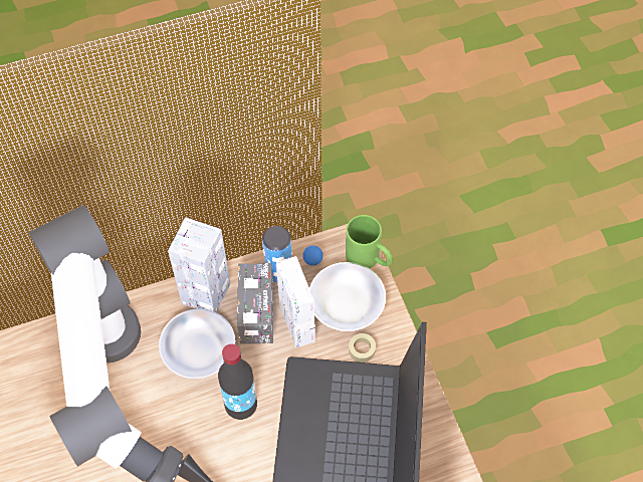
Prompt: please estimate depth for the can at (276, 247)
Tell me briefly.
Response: Measured from the camera, the can at (276, 247) is 195 cm away.

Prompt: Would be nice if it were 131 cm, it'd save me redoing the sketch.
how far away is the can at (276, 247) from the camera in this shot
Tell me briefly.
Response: Relative to the camera, the can at (276, 247) sits at a depth of 195 cm.

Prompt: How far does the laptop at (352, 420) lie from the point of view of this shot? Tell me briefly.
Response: The laptop at (352, 420) has a depth from the camera of 191 cm.

